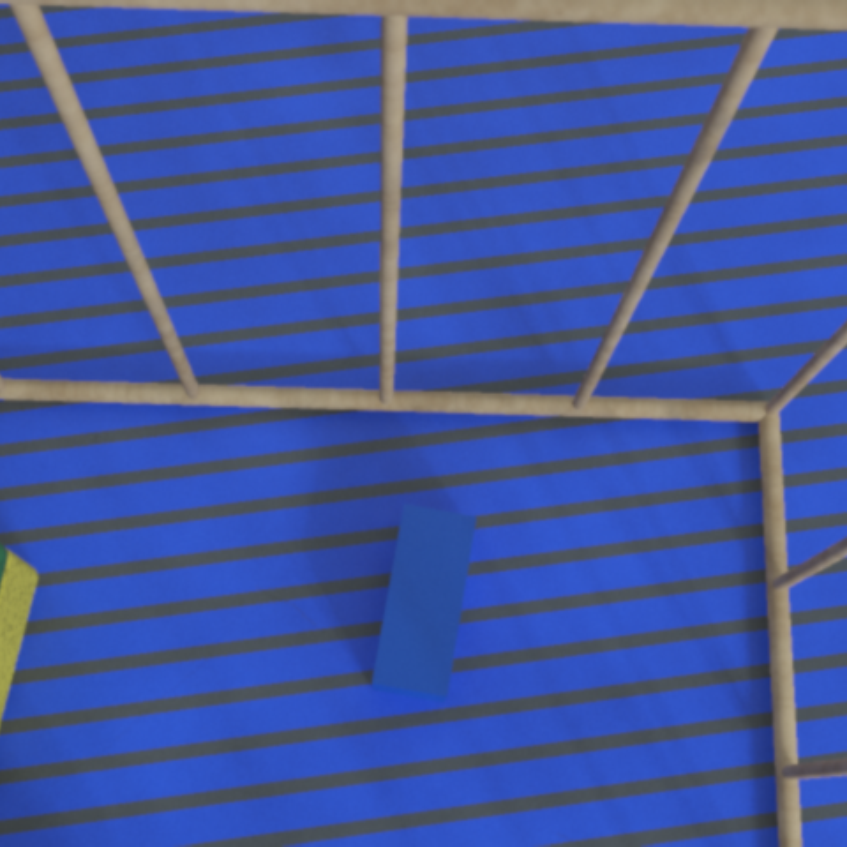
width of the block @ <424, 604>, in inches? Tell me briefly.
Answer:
Approximately 0.7 in.
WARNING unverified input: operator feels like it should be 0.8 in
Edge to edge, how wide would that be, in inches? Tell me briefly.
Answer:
Close to 0.7 in.
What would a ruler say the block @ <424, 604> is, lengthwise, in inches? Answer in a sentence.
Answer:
It's about 1.8 in long.
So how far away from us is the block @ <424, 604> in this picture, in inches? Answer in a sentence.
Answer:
The depth is 12.8 in.
